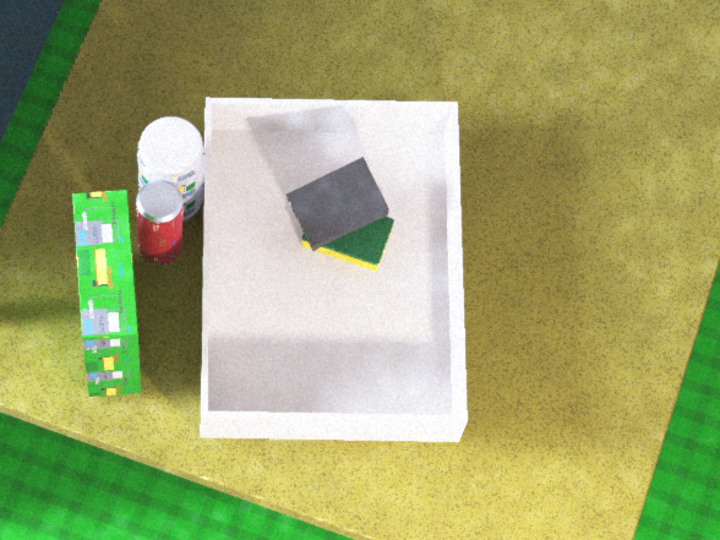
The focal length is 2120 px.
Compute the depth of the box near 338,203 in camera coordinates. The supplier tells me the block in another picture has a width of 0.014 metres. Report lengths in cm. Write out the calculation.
Physical size ~ 7.0 cm
Endpoints: (324, 176), (351, 230)
Size in pixels = sqrt((351 - 324)**2 + (230 - 176)**2) = 60 px
Distance from the camera = focal length * physical size / size in pixels = 2120 * 7.0 / 60 = 247.3 cm
